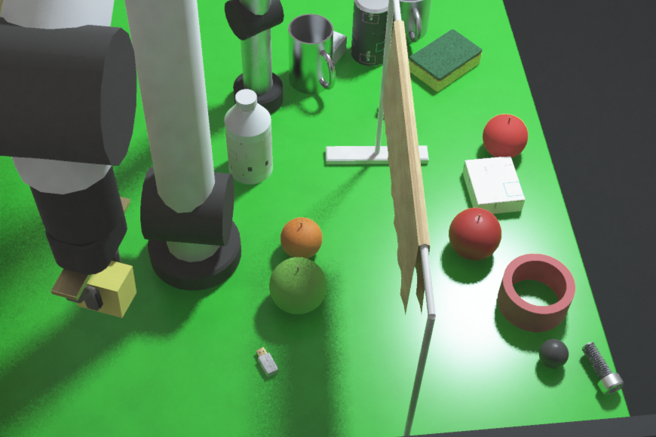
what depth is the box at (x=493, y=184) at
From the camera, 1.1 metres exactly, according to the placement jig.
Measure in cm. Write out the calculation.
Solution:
Depth = 110.0 cm, as given
So the depth is 110.0 cm.
